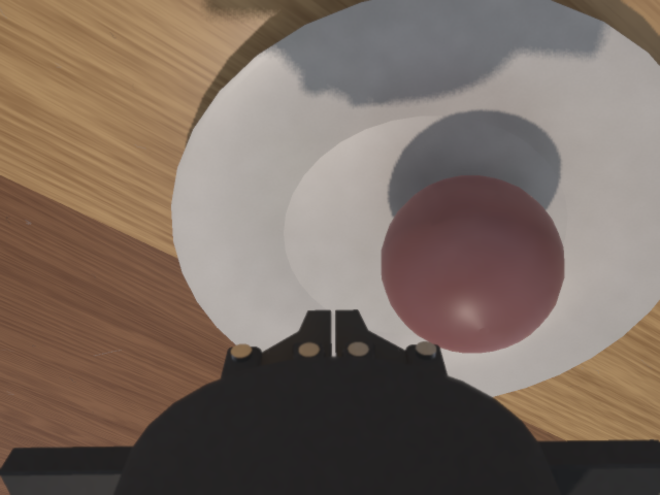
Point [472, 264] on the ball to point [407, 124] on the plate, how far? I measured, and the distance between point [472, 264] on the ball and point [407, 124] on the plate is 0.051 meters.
0.051 meters
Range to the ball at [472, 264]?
0.131 meters
